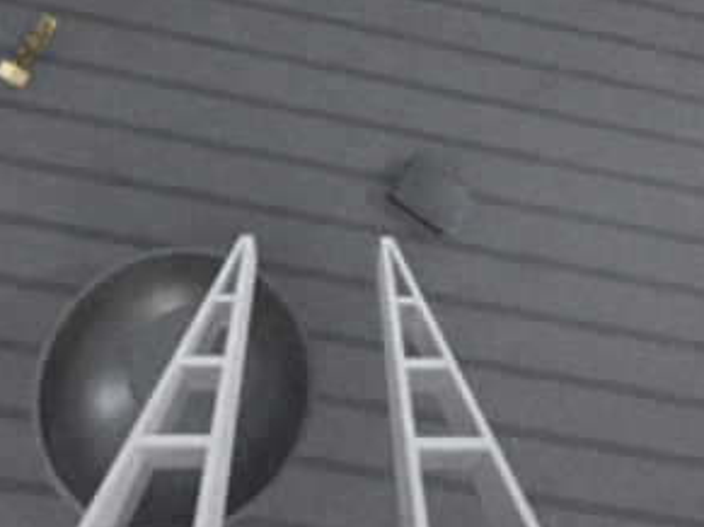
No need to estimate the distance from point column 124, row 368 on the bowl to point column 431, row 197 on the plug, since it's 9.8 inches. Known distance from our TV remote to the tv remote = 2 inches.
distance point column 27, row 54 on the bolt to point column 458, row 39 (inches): 13.5
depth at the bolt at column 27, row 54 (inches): 11.6
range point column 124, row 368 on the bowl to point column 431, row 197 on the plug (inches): 9.8
